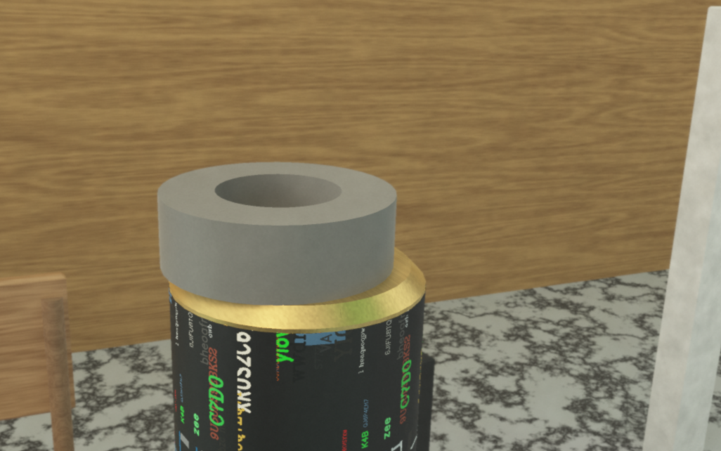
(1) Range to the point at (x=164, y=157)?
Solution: I'd say 107.9 in.
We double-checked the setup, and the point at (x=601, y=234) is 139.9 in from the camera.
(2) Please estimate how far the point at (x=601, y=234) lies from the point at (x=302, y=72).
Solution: It comes to 59 in.
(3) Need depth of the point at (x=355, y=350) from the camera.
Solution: It's 7.7 in away.
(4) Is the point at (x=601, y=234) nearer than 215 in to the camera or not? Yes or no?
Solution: Yes.
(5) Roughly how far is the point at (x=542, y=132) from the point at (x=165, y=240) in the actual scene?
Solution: 125.8 in
